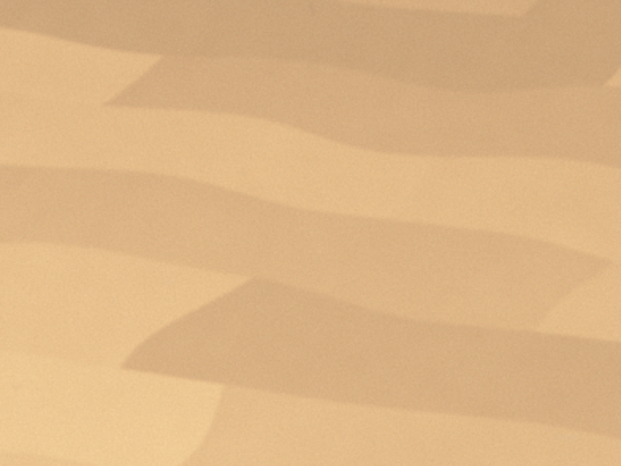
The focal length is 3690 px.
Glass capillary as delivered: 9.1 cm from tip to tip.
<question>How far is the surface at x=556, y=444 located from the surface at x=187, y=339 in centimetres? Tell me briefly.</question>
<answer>approx 11.6 centimeters</answer>
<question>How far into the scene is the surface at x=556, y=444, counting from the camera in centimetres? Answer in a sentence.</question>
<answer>The depth is 89.9 centimeters.</answer>
